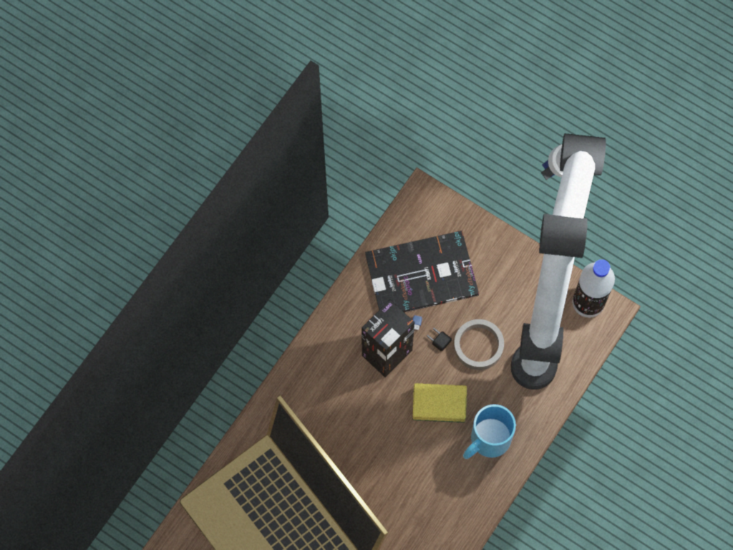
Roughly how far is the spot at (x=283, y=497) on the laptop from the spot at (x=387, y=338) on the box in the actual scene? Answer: 1.2ft.
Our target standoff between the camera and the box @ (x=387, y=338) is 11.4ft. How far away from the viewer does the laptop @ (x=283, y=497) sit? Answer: 10.8ft.
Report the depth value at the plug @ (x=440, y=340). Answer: 11.1ft.
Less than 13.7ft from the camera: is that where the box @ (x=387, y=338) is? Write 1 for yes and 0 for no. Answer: 1
